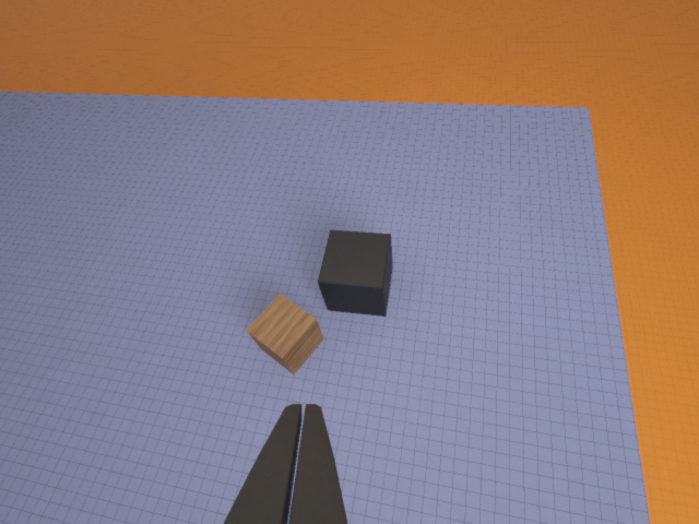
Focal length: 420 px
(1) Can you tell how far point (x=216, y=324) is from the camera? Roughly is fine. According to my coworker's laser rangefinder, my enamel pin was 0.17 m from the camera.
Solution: The camera sees point (x=216, y=324) at a depth of 0.38 m.
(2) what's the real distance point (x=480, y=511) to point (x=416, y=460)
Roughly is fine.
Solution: As the crow flies, point (x=480, y=511) to point (x=416, y=460) is 0.05 m.
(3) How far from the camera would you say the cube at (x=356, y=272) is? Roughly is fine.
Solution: The distance from the camera to the cube at (x=356, y=272) is 0.33 m.
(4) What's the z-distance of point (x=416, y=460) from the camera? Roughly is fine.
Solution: Along the camera's viewing axis, point (x=416, y=460) is 0.3 m out.
